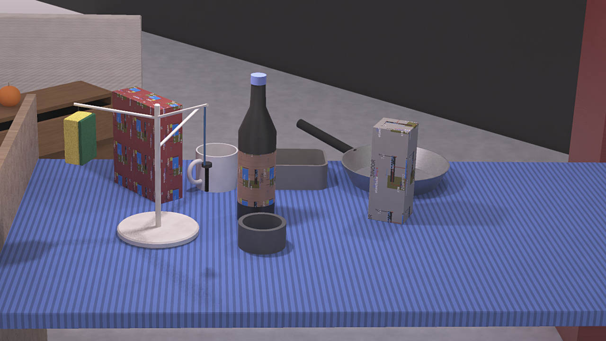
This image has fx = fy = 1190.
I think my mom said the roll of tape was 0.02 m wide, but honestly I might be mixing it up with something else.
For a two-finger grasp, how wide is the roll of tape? Around 0.09 m.
